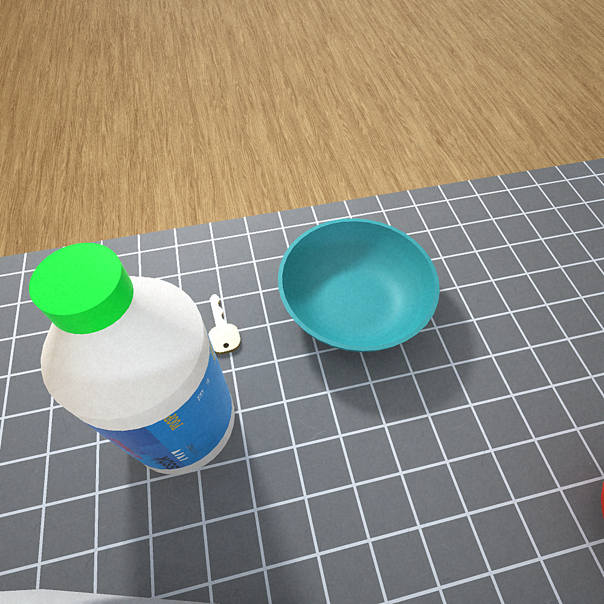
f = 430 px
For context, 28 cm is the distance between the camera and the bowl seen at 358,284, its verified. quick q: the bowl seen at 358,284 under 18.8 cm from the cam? No.
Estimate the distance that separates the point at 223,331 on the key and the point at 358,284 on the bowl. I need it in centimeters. 9.1
